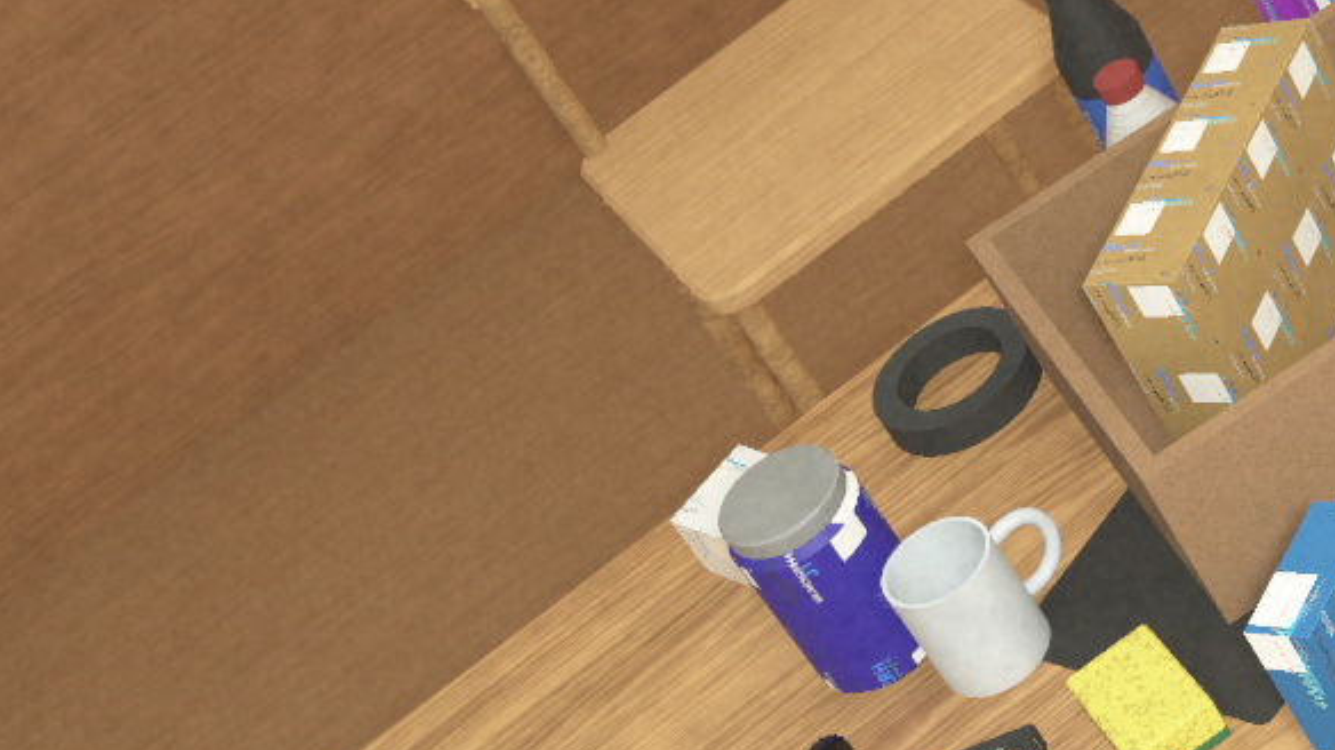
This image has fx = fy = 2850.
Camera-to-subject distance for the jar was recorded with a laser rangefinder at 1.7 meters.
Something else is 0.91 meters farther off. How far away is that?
2.61 meters
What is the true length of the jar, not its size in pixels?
0.16 meters
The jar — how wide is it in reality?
0.09 meters
